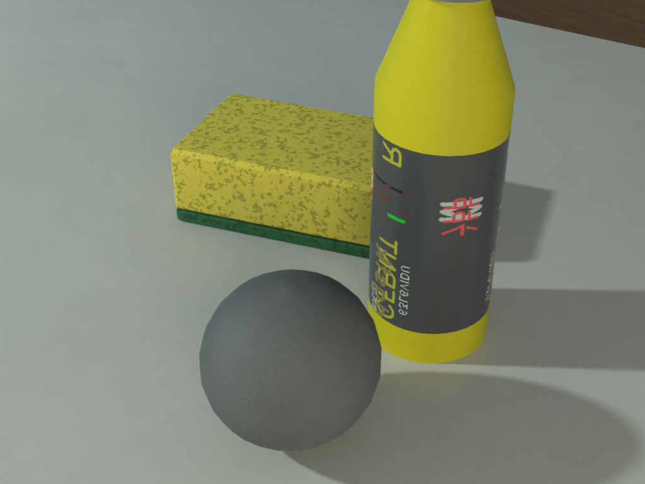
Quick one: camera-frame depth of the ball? about 284 millimetres
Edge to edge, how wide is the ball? about 58 millimetres
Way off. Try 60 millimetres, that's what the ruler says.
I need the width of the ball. 60 millimetres
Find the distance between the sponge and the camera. about 417 millimetres
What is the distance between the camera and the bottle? about 324 millimetres
